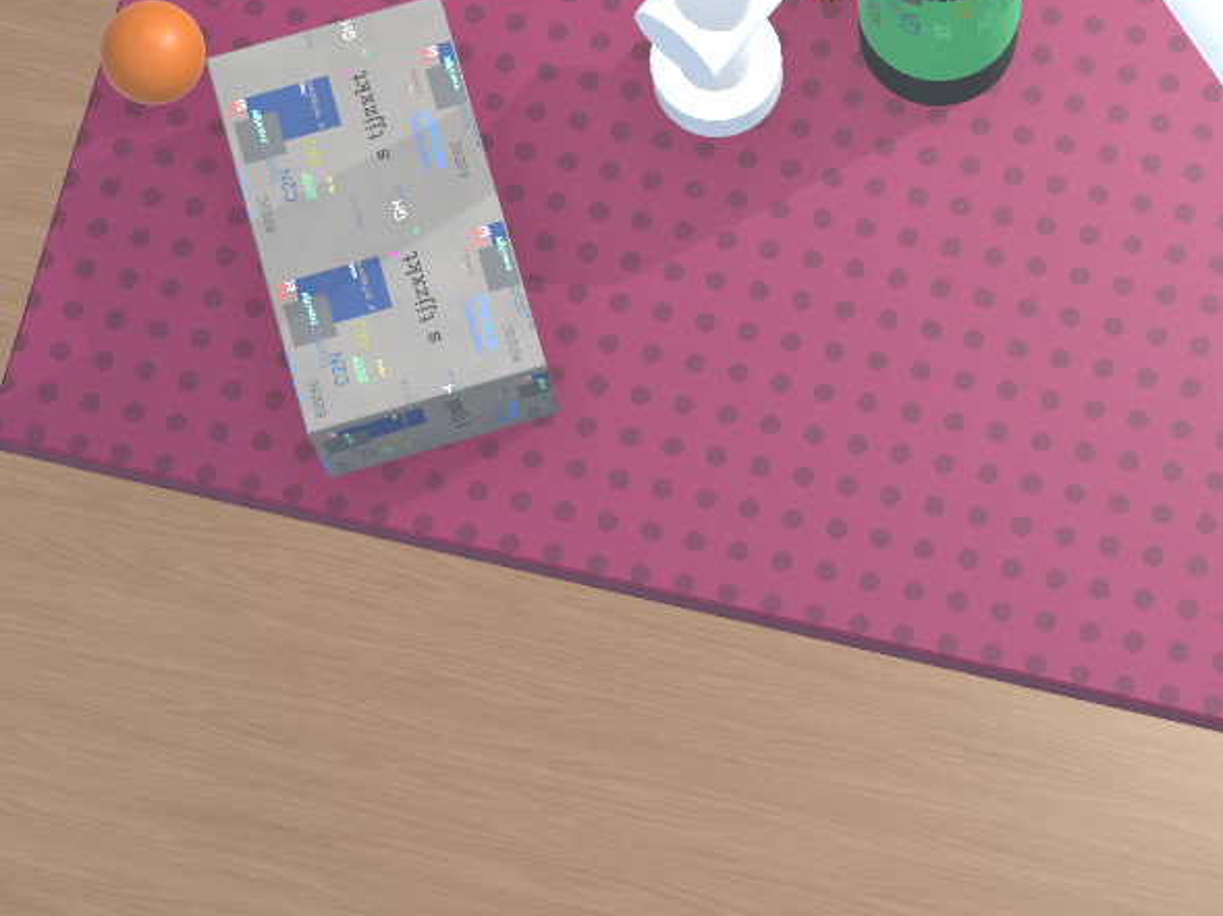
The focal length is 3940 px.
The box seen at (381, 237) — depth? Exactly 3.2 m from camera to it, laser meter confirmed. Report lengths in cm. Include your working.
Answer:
Distance from the camera ≈ 320.0 cm (as stated)
So the depth is 320.0 cm.
